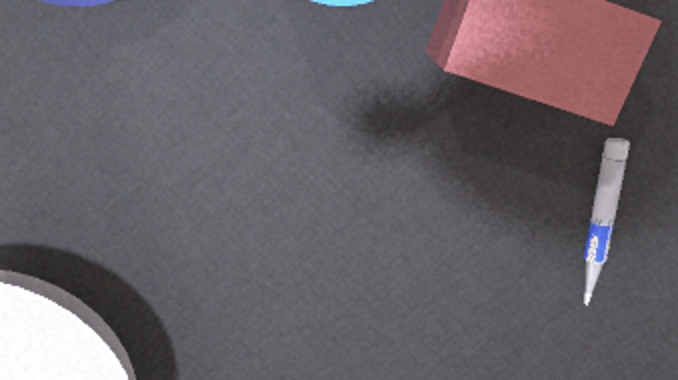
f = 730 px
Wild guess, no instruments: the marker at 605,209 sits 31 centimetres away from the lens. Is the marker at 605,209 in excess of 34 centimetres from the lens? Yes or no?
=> yes
